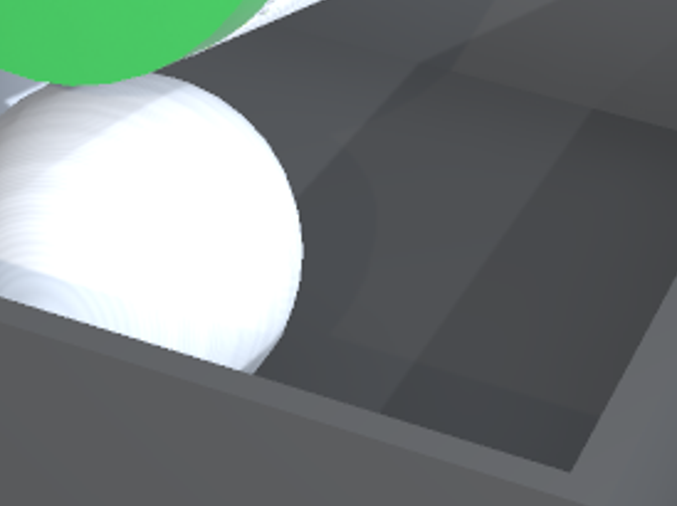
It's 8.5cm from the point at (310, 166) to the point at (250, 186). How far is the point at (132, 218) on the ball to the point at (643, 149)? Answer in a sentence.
The Euclidean distance from the point at (132, 218) on the ball to the point at (643, 149) measures 13.3cm.
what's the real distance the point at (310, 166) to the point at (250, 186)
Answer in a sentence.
Measured in 3D, the distance from the point at (310, 166) to the point at (250, 186) is 8.5cm.
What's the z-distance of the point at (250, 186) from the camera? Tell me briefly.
The camera depth at the point at (250, 186) is 26cm.
